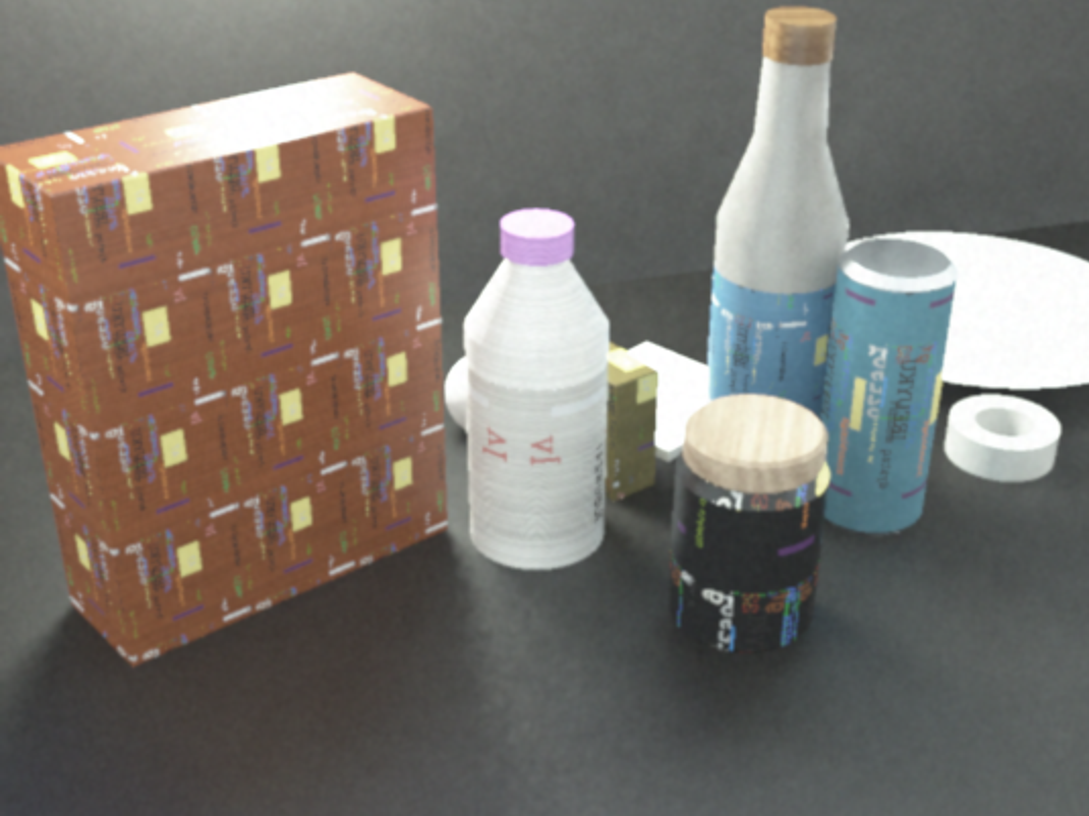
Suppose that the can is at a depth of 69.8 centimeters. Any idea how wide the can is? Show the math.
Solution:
Distance = 69.8 cm (your figure)
Endpoints: (827, 378), (939, 395)
Apparent size = √((939 − 827)² + (395 − 378)²) = 113 px
Focal length ≈ 1530 px
True size = distance × apparent size / focal length = 69.8 × 113 / 1530 = 5.2 cm
